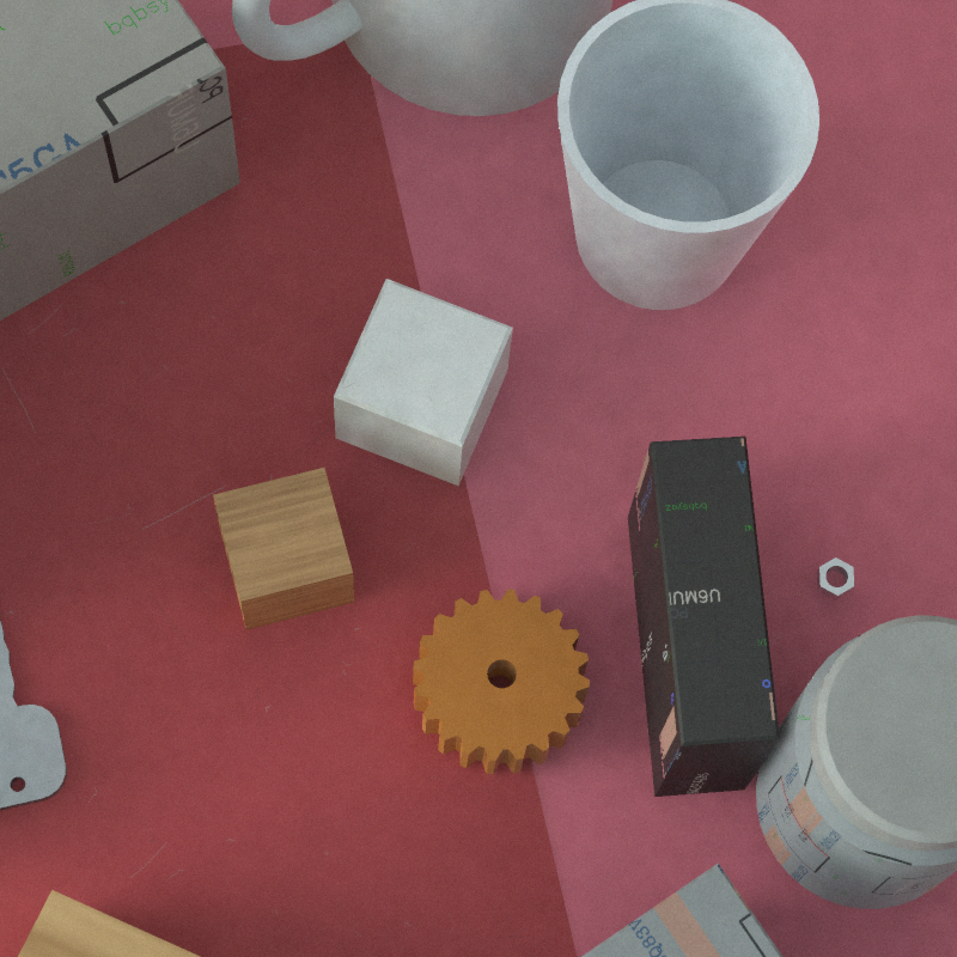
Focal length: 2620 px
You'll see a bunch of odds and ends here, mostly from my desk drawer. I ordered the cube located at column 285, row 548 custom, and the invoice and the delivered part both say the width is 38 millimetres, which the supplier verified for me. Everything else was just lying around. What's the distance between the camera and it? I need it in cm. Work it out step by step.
Real size = 3.8 cm (as stated)
Edge pixels: (228, 562), (341, 533)
Apparent size = √((341 - 228)² + (562 - 533)²) = 117 px
Depth = focal length · real size / apparent size = 2620 · 3.8 / 117 = 85.1 cm
